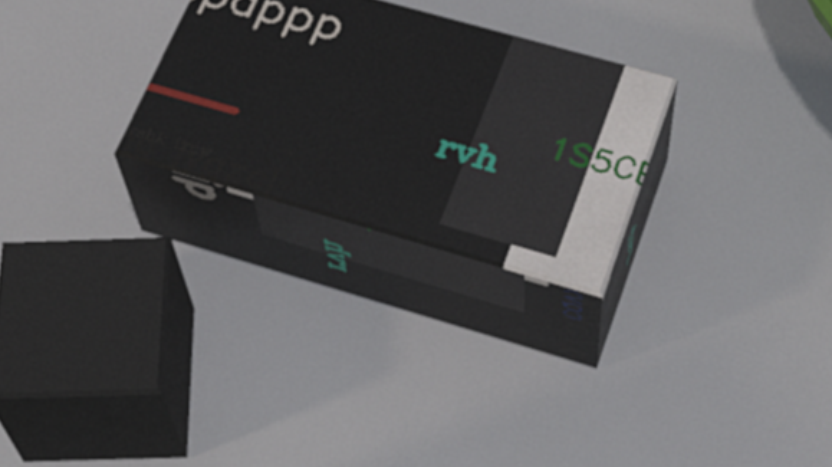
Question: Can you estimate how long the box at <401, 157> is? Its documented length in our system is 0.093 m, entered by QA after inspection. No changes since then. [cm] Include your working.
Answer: Real size = 9.3 cm (your figure)
So the length is 9.3 cm.
